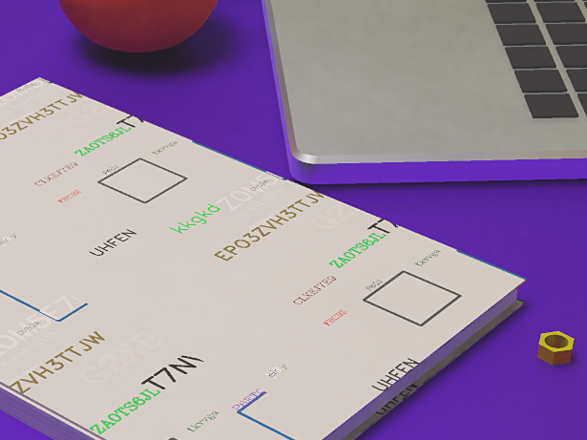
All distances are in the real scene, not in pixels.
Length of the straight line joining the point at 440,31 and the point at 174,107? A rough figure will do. About 11 cm, straight-line.
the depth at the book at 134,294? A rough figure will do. It's 57 cm away.
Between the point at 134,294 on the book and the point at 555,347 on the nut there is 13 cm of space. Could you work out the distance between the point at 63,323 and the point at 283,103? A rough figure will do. I get 16 cm.
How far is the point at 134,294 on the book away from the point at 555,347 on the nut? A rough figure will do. 13 cm, as you mentioned.
